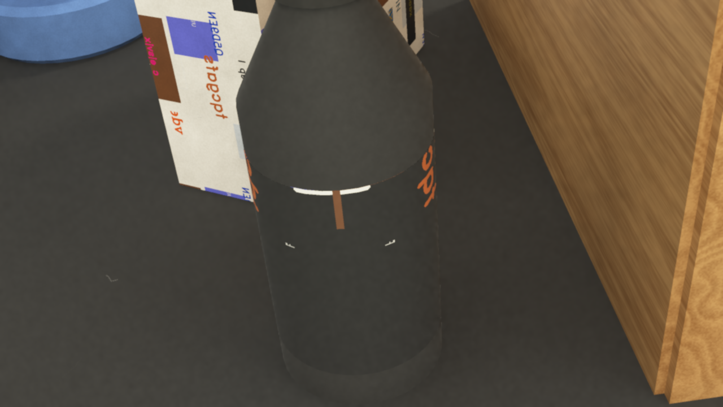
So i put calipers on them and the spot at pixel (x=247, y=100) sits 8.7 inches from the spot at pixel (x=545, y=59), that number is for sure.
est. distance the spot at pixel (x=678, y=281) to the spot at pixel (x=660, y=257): 0.5 inches
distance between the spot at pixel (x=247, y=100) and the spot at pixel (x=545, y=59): 8.7 inches
